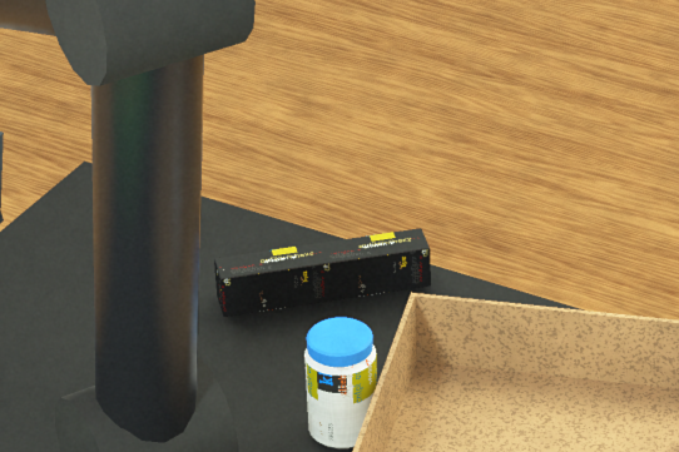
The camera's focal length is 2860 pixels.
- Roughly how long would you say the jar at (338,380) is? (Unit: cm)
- ~11 cm
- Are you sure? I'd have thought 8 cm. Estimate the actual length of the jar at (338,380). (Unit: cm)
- ~11 cm
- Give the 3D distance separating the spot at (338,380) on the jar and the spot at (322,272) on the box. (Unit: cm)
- ~23 cm
